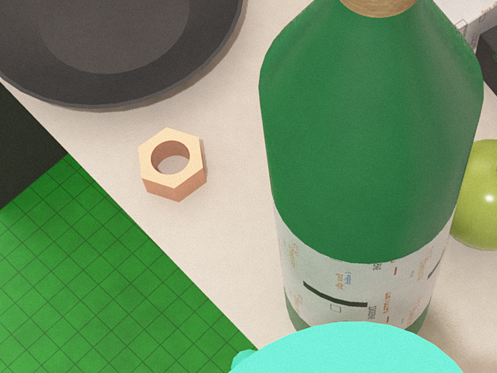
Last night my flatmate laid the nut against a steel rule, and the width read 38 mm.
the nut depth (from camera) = 589 mm.
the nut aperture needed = 38 mm.
